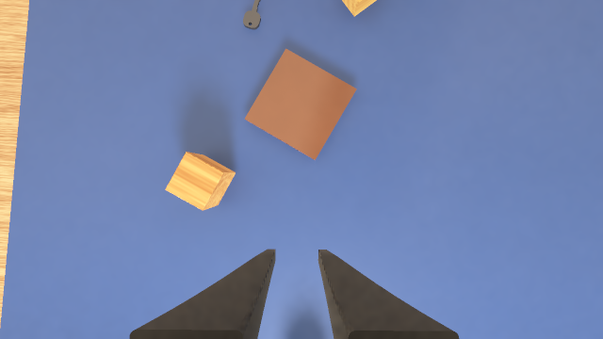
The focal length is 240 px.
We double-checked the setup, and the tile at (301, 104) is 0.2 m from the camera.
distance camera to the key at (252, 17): 0.206 m.
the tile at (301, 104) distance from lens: 0.2 m.
